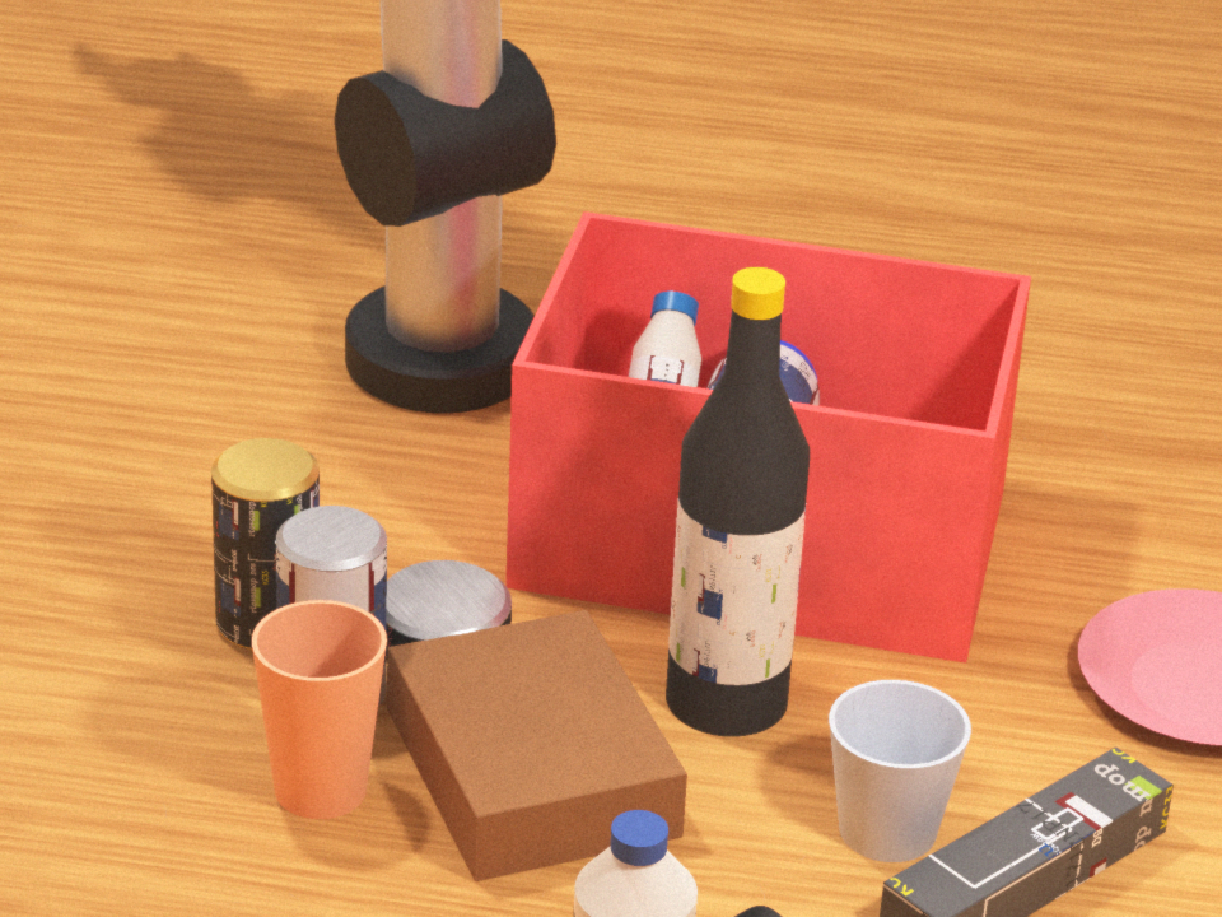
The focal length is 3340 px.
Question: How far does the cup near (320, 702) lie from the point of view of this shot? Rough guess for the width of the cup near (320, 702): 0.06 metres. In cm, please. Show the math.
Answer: Actual size: about 6.6 cm
Endpoints: (262, 709), (377, 709)
Apparent size = 377 - 262 = 115 px
Distance = focal length * actual size / apparent size = 3340 * 6.6 / 115 = 191.7 cm
